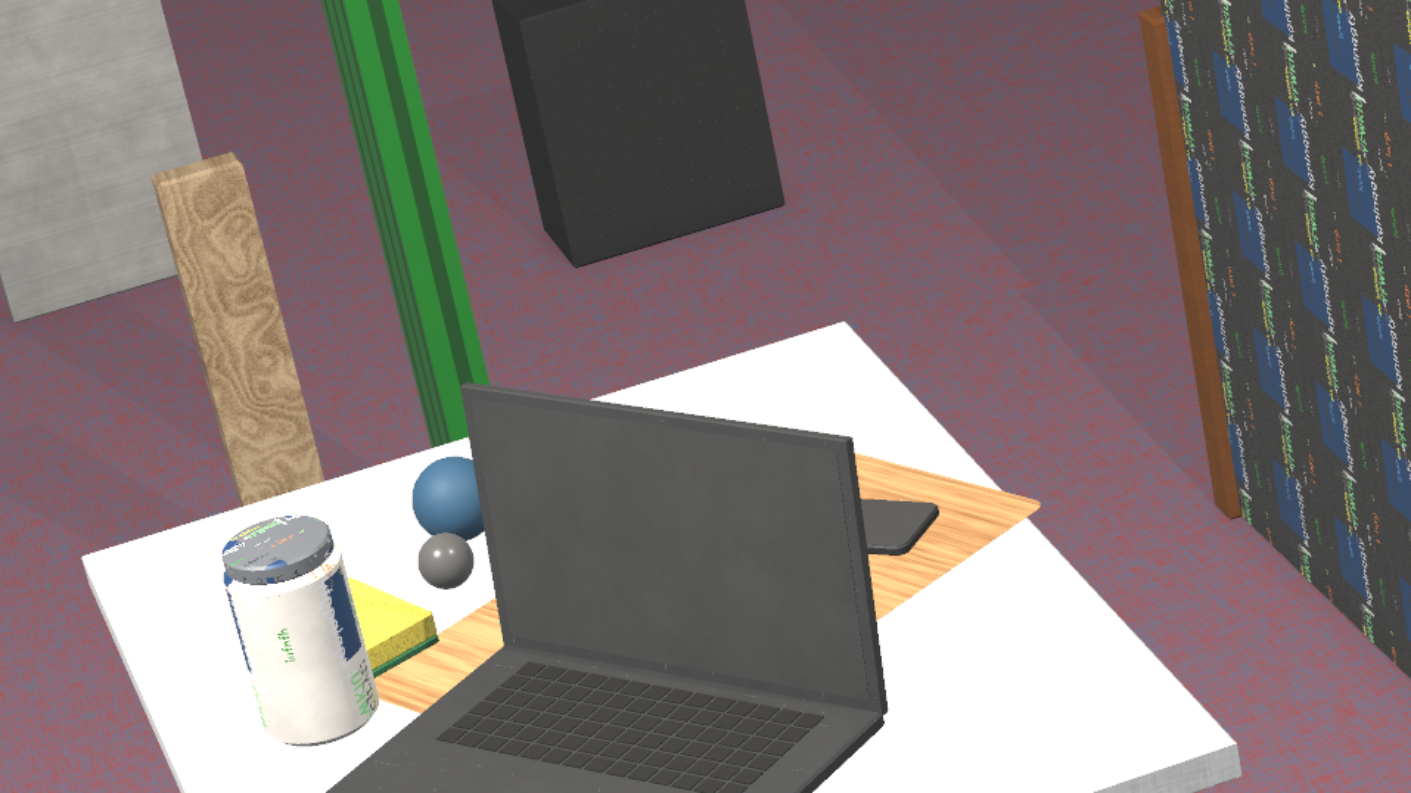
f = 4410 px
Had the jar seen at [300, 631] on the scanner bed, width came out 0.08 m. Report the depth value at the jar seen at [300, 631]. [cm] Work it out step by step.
Real size = 8.0 cm (from the question)
Opposite edges: (241, 646), (357, 615)
Size in pixels = √((357 − 241)² + (646 − 615)²) = 120 px
Distance from the camera = focal length × real size ÷ size in pixels = 4410 × 8.0 ÷ 120 = 294.0 cm
